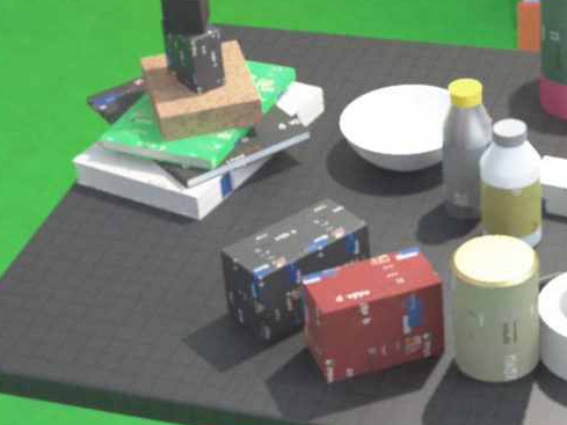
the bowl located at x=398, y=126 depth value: 1.98 metres
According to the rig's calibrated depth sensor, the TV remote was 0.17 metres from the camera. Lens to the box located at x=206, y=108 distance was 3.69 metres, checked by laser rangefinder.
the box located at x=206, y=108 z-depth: 3.69 metres
